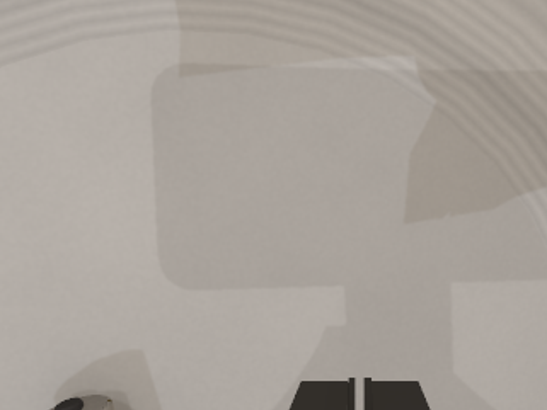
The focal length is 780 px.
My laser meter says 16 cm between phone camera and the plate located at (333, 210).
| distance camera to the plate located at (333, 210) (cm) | 16 |
